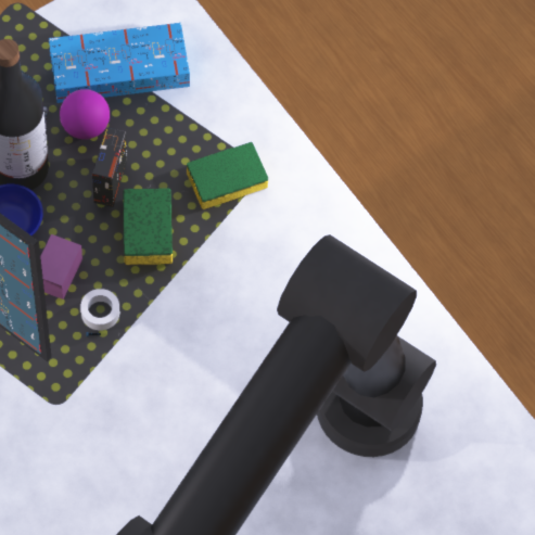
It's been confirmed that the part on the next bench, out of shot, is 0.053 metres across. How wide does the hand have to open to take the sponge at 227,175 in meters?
0.07
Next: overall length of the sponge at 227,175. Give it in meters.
0.1
